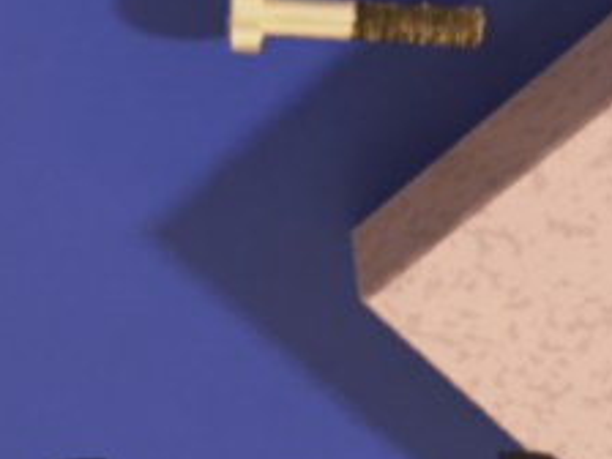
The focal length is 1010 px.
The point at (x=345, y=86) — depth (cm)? 15.6 centimeters
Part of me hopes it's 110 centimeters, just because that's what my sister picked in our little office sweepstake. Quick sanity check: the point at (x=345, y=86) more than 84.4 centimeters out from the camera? nope
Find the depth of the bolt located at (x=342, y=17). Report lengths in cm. 14.3 centimeters
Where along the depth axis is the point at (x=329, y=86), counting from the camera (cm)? 15.6 centimeters
